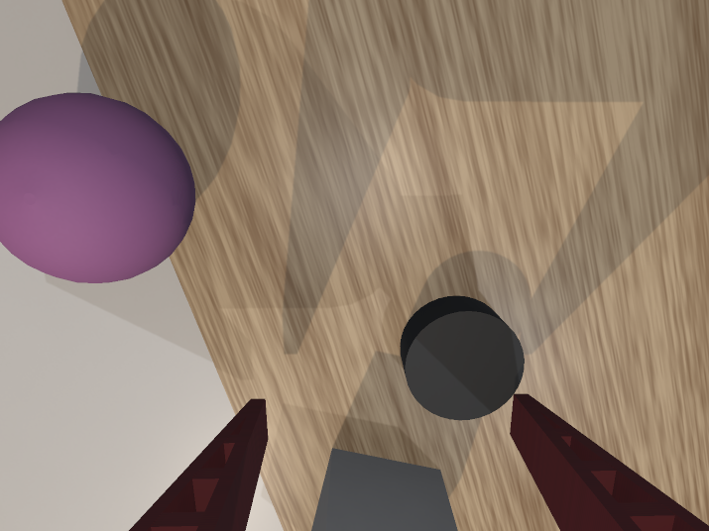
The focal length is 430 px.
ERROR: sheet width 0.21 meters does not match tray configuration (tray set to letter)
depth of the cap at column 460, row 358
Around 0.109 meters
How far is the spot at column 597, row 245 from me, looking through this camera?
Around 0.116 meters
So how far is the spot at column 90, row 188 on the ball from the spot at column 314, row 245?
Around 0.055 meters
